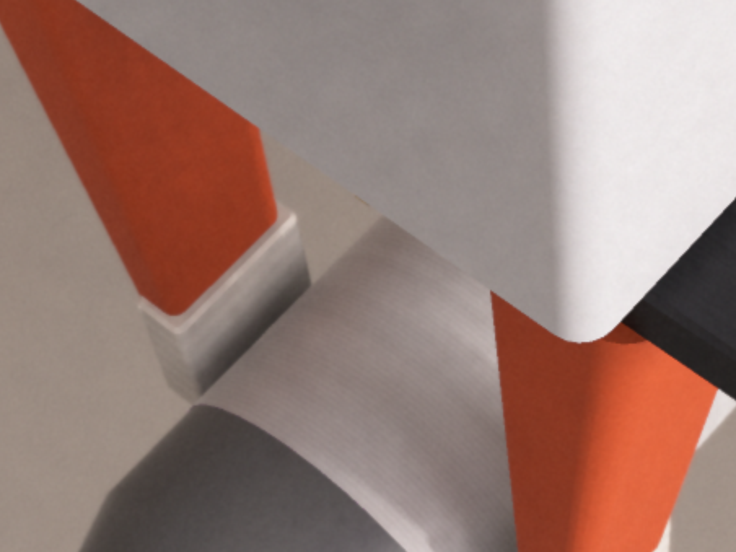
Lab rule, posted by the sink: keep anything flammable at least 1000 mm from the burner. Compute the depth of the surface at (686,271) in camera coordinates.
About 147 mm.

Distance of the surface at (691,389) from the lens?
About 177 mm.

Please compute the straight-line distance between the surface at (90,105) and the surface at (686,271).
About 69 mm.

